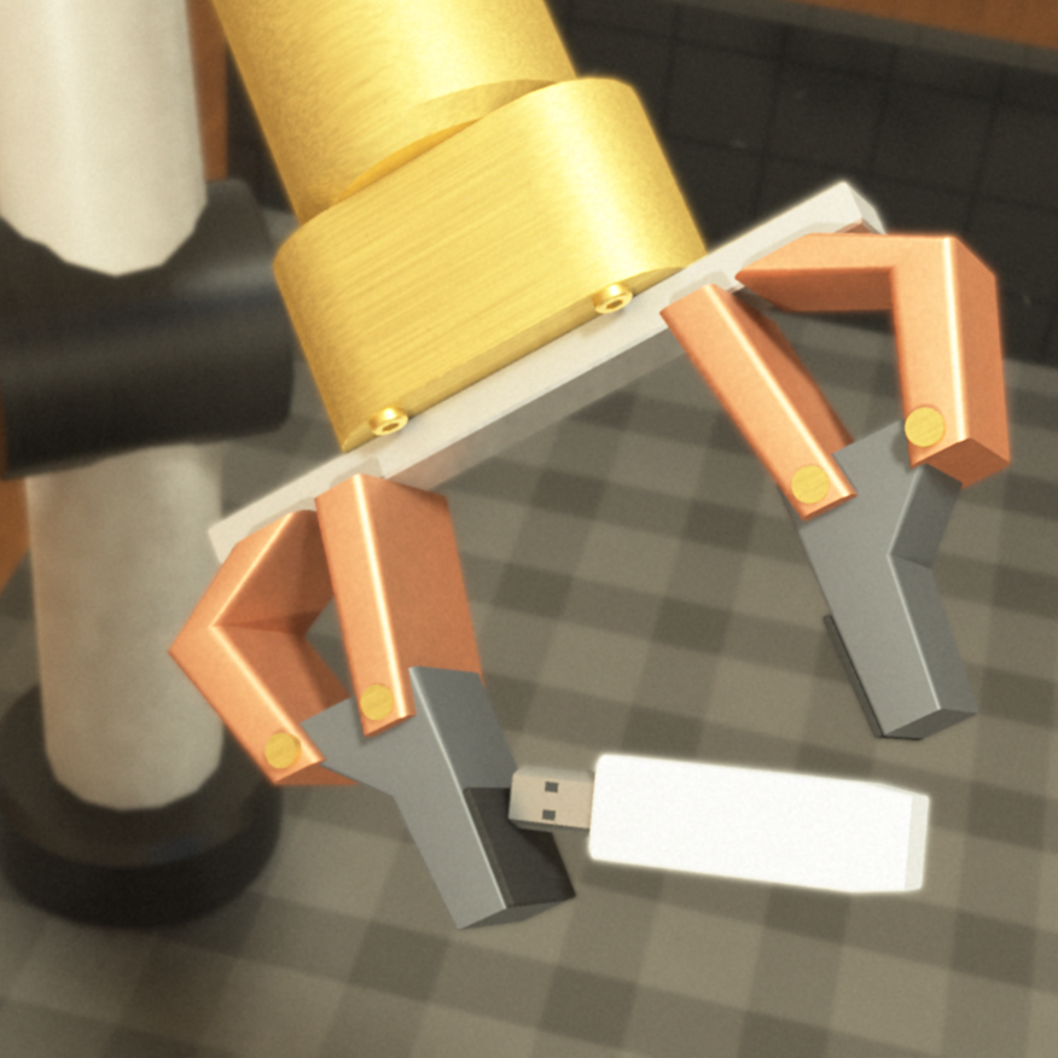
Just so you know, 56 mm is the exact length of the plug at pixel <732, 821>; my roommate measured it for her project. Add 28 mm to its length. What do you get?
84 mm
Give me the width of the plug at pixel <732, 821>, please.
14 mm
